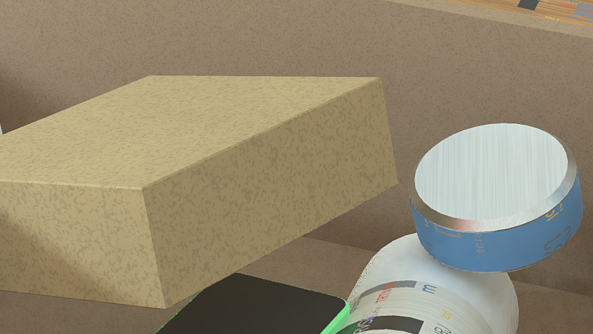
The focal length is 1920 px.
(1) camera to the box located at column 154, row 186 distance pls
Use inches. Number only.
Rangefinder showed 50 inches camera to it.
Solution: 50
